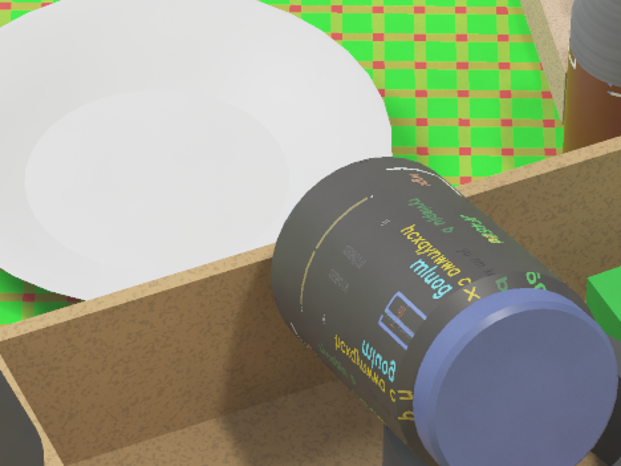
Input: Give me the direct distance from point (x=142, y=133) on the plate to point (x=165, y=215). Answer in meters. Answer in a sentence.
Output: A string stretched from point (x=142, y=133) on the plate to point (x=165, y=215) would measure 0.05 meters.
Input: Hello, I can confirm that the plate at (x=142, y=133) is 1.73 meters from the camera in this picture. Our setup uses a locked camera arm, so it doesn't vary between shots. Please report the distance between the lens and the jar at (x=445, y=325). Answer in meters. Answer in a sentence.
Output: Relative to the camera, the jar at (x=445, y=325) sits at a depth of 1.48 meters.
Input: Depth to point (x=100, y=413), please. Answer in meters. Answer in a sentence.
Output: Along the camera's viewing axis, point (x=100, y=413) is 1.61 meters out.
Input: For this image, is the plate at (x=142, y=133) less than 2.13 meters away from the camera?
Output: Yes
